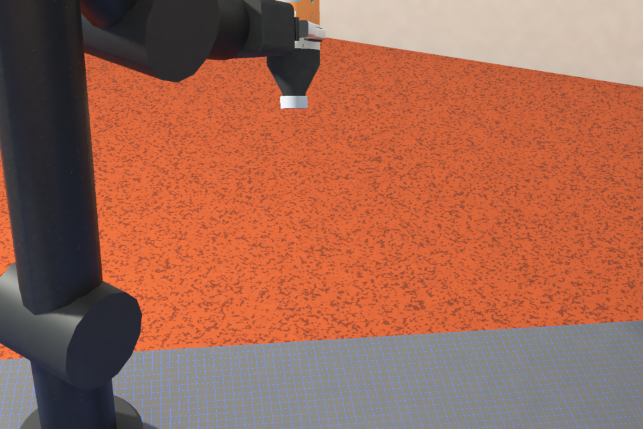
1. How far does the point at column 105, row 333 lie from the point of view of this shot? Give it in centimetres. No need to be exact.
Approx. 88 cm
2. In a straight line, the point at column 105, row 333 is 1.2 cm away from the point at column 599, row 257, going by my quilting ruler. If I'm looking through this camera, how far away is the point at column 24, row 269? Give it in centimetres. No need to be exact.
Approx. 84 cm
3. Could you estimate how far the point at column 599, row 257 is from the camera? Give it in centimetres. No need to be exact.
Approx. 249 cm
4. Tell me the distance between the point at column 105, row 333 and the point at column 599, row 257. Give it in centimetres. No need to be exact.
It looks closer to 185 cm, so I'd double-check that 1.2 cm.
